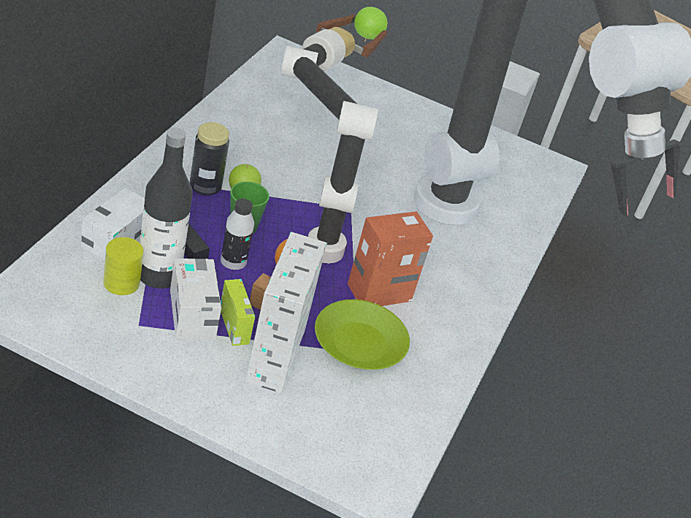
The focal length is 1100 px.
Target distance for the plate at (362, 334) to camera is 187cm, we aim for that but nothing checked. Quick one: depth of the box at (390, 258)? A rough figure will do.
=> 189cm
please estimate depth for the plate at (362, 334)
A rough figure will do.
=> 190cm
